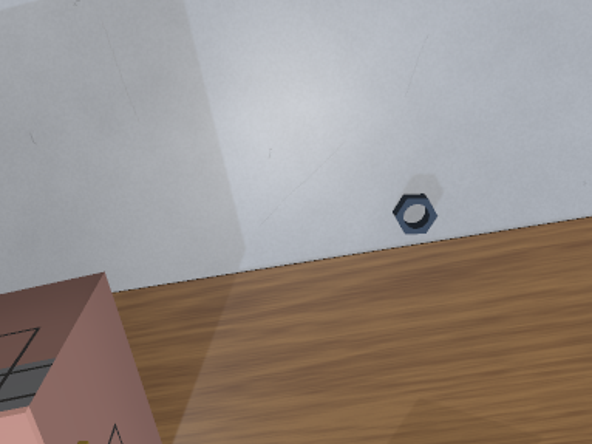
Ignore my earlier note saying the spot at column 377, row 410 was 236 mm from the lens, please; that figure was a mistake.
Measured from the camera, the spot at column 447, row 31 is 178 mm away.
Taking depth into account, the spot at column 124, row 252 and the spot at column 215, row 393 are 51 mm apart.
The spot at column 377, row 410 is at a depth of 209 mm.
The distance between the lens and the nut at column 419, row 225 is 190 mm.
